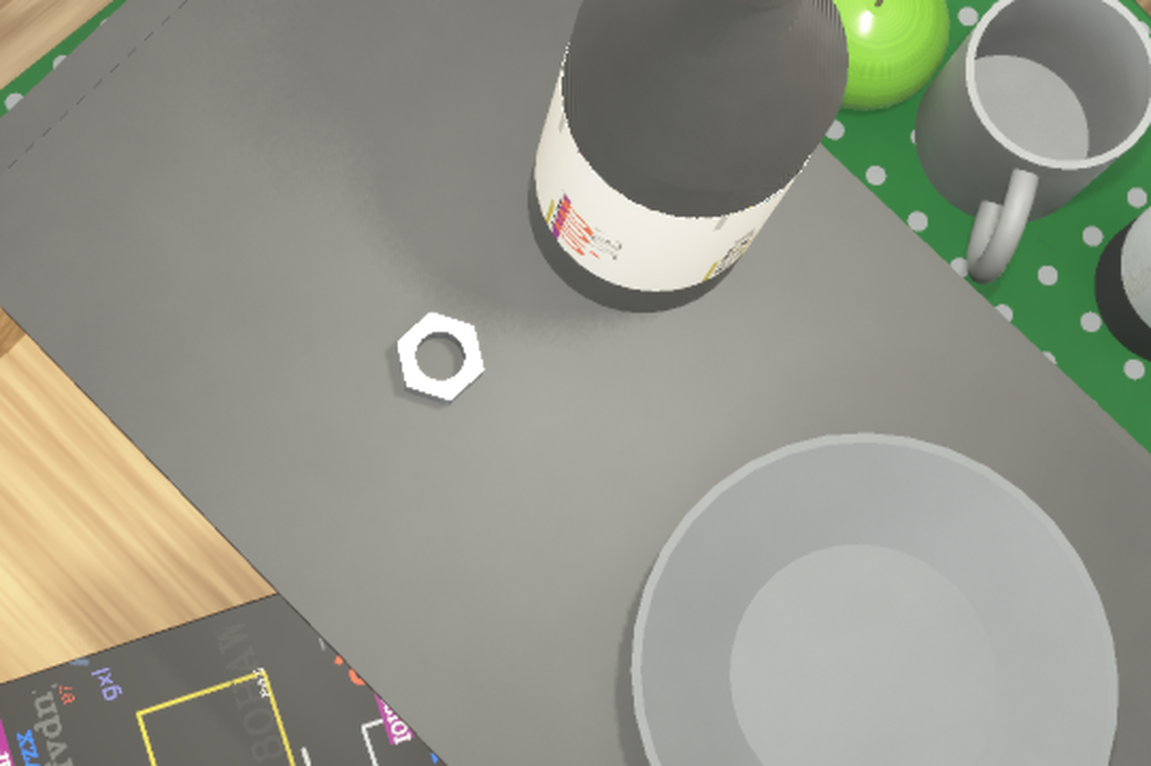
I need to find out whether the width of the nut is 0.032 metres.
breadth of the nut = 0.028 metres
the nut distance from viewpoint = 0.945 metres
